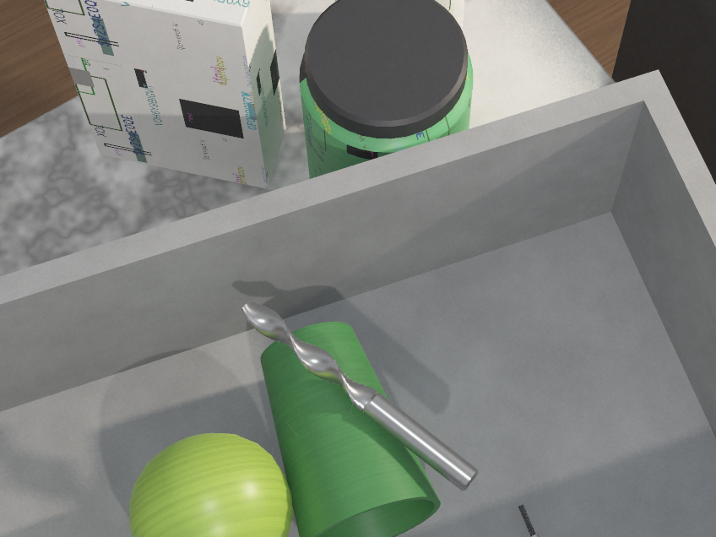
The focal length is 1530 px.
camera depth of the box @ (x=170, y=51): 71.7 centimeters
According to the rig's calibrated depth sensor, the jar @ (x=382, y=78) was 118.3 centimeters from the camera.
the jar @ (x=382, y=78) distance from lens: 118.3 centimeters
